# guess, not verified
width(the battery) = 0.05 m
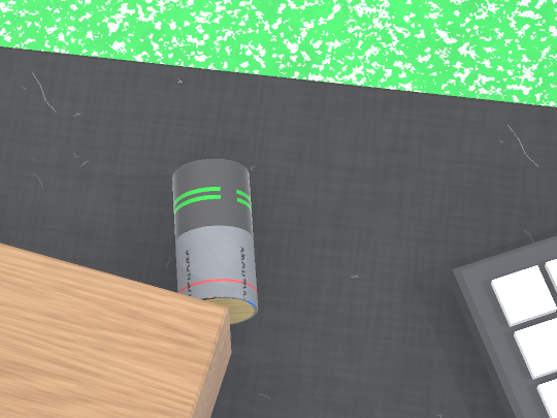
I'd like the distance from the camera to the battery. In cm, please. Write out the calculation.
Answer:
Physical size ≈ 2.5 cm
Opposite edges: (175, 244), (252, 239)
Apparent size = sqrt((252 - 175)^2 + (244 - 239)^2) = 77 px
Focal length ≈ 1590 px
Depth = focal length * physical size / apparent size = 1590 * 2.5 / 77 = 51.6 cm
